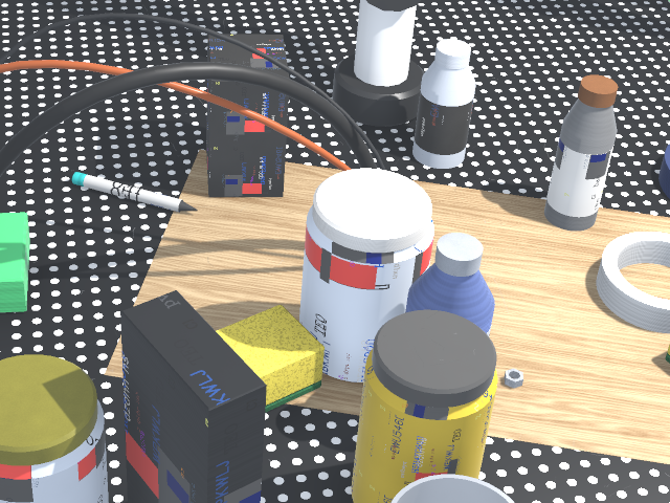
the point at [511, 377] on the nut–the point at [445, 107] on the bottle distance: 280 mm
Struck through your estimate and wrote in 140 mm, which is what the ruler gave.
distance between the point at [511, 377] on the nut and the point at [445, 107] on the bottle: 140 mm
